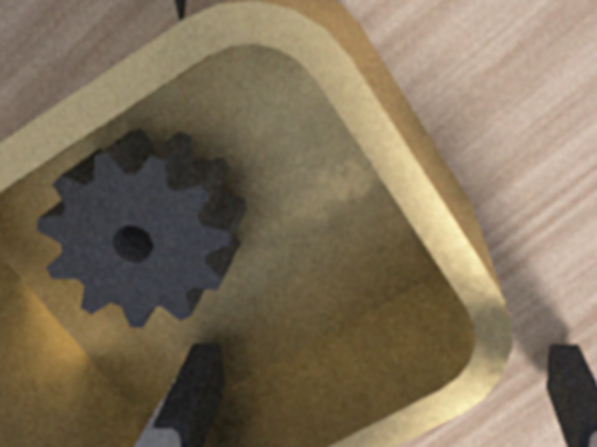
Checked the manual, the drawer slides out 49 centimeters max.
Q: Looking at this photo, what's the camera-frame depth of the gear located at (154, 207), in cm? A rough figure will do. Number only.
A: 12
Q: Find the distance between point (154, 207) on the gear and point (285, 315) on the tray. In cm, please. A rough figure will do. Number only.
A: 4
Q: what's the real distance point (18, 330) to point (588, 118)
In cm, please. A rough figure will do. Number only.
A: 13
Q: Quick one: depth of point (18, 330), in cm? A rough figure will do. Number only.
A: 15
